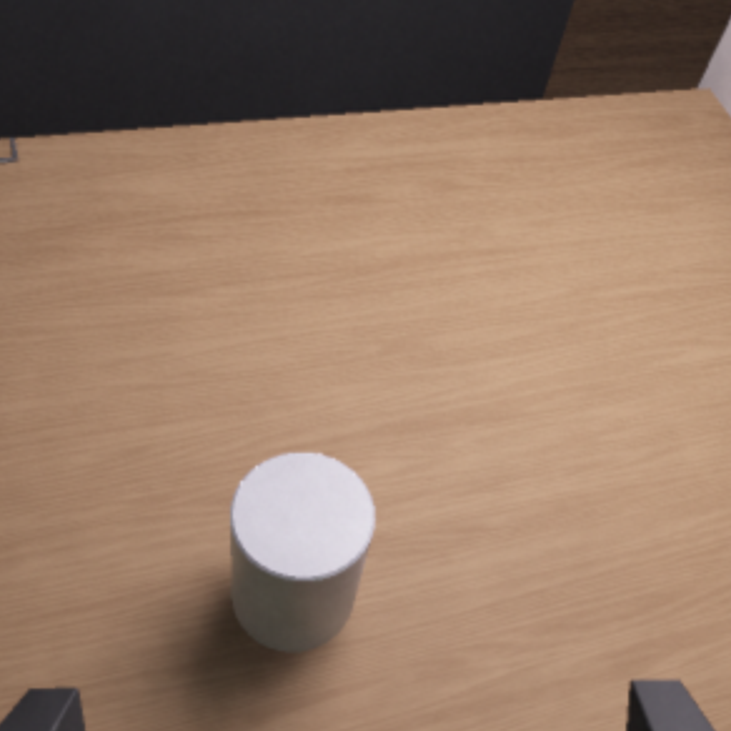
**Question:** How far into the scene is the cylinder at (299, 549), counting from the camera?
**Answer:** The camera sees the cylinder at (299, 549) at a depth of 0.327 meters.

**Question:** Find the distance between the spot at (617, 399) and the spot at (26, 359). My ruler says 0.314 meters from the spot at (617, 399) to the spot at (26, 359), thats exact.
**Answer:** The direct distance between the spot at (617, 399) and the spot at (26, 359) works out to 0.314 meters.

